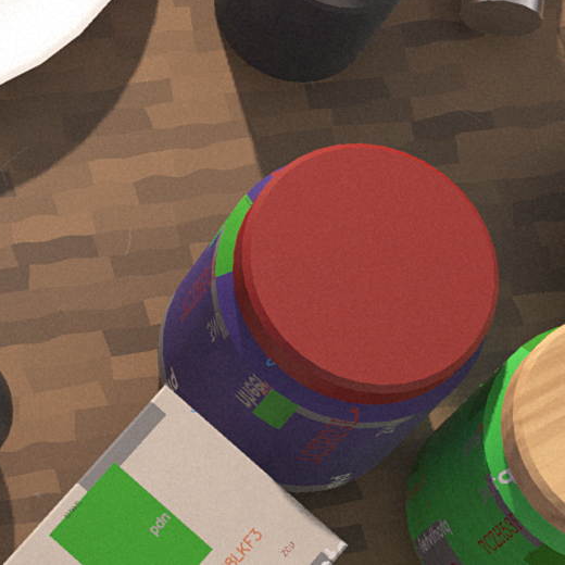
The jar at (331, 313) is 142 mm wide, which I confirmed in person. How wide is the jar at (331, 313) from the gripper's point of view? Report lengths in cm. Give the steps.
Real size ~ 14.2 cm, as given
Answer: 14.2 cm
